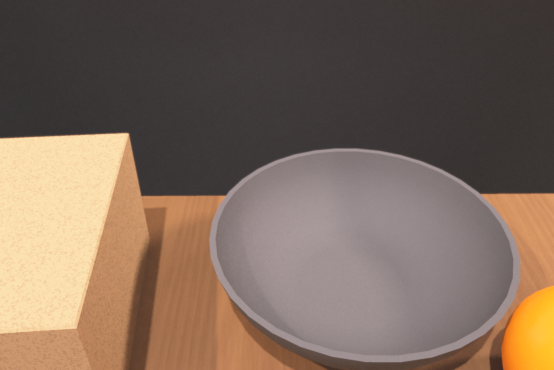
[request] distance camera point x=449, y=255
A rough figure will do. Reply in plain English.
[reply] Looks like 28cm.
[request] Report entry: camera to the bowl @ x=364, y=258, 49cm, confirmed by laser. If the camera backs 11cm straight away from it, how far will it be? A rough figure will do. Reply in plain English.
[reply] It works out to 60cm.
